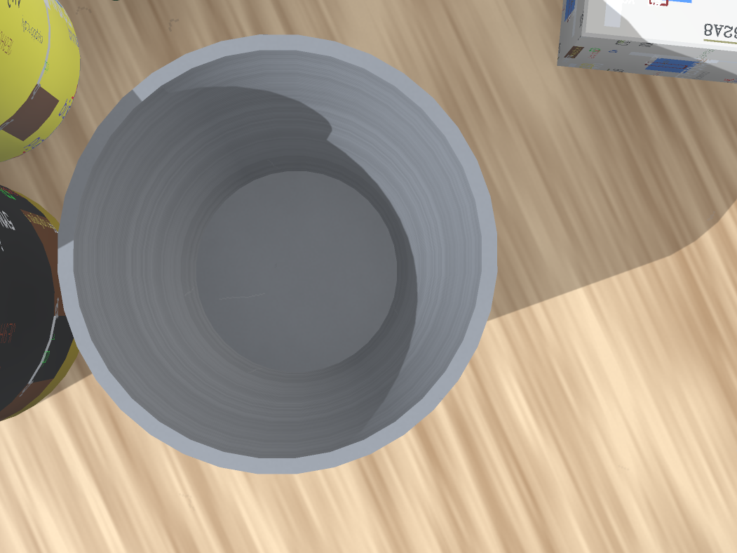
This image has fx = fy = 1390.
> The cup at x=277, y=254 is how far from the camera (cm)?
36.6 centimeters.
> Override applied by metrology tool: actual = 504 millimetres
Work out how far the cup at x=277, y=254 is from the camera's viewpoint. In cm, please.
50.4 centimeters.
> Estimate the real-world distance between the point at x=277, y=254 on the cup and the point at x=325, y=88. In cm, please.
11.8 centimeters.
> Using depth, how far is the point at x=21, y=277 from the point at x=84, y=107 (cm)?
12.3 centimeters.
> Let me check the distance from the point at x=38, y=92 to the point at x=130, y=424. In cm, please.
12.7 centimeters.
